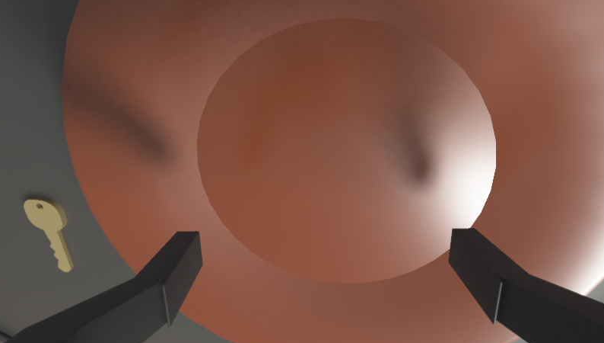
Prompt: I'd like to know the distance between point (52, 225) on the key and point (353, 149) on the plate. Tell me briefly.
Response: Estimated: 17.1 cm.

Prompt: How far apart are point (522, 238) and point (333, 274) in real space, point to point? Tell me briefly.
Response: ~8.7 cm

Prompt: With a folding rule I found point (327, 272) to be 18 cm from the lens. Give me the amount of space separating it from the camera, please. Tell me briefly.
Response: The camera is 18 cm from point (327, 272).

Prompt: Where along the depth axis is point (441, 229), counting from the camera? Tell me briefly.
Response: It's 15.7 cm away.

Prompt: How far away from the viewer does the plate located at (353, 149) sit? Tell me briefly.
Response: Depth: 14.4 cm.

